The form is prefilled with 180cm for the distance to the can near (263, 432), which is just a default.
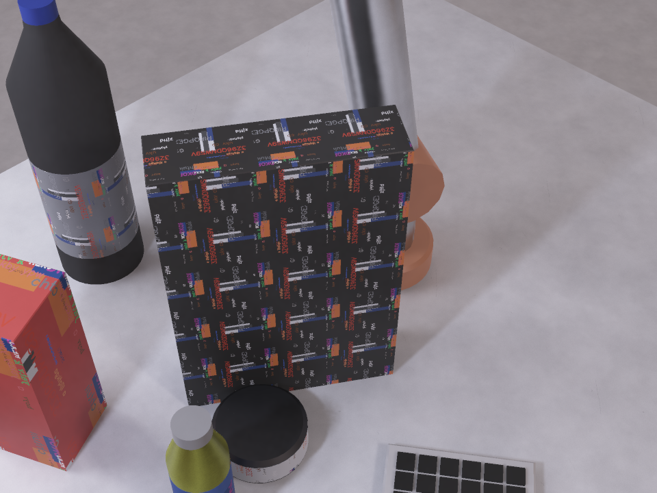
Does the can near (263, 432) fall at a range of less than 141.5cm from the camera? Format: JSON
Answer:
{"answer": true}
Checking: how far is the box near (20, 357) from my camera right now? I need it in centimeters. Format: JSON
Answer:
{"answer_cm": 67.1}
